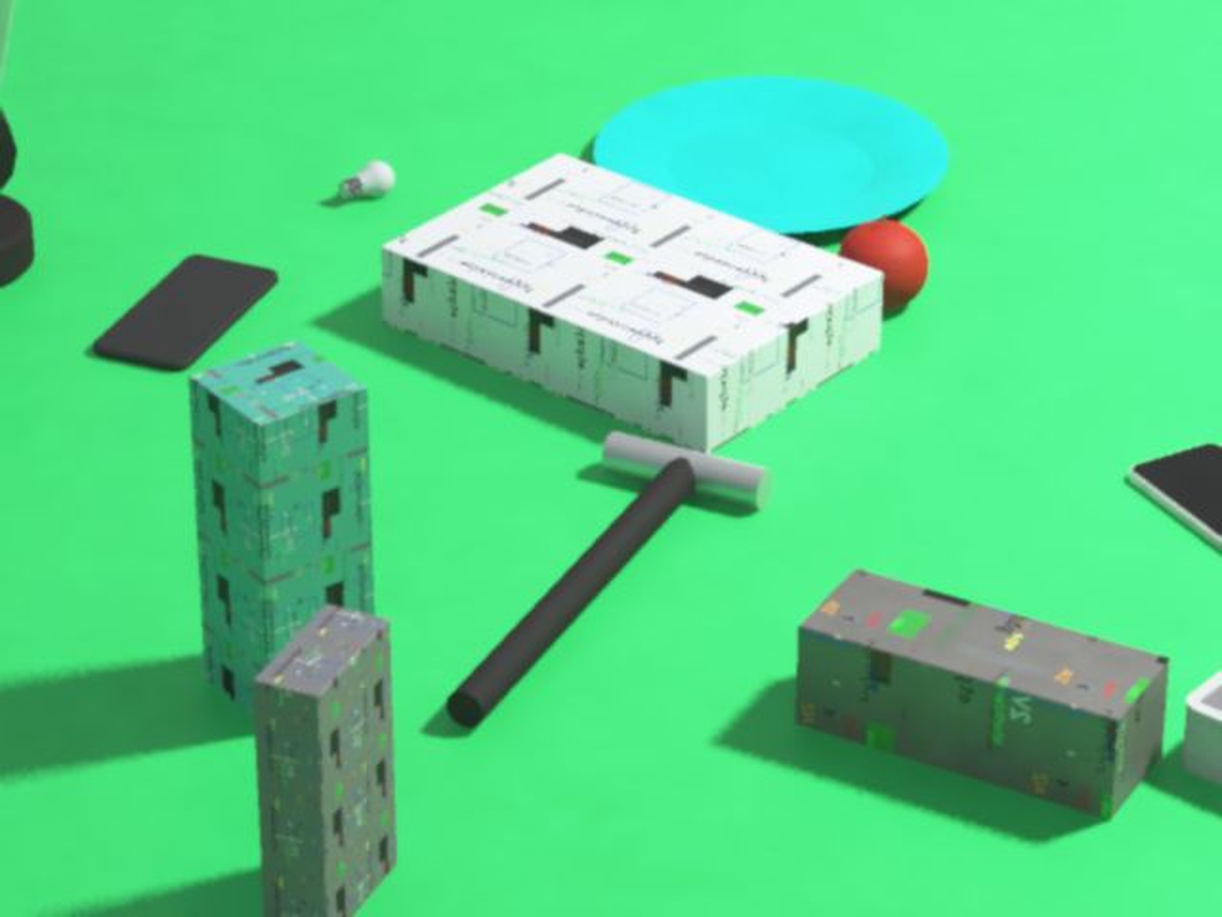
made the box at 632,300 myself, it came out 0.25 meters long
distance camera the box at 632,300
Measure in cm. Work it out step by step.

Real span = 25.0 cm, as given
Edges: (421, 225), (833, 378)
Span in the image = √((833 - 421)² + (378 - 225)²) = 439 px
Focal length ≈ 4290 px
Depth = focal length · real span / span in the image = 4290 · 25.0 / 439 = 244.3 cm
